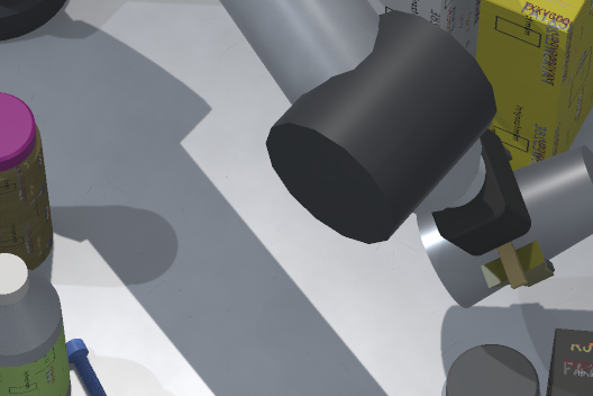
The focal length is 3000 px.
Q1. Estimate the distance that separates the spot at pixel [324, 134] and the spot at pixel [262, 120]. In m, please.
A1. 0.45 m.

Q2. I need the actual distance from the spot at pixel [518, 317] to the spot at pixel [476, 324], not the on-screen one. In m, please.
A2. 0.03 m.

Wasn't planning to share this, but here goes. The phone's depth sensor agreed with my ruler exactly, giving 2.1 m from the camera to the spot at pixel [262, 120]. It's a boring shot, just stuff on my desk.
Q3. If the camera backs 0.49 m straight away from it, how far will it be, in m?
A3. 2.59 m.

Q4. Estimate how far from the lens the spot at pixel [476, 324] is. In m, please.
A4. 2.01 m.

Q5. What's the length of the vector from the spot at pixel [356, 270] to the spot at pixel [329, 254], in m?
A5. 0.02 m.

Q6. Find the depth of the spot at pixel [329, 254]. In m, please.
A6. 2.04 m.

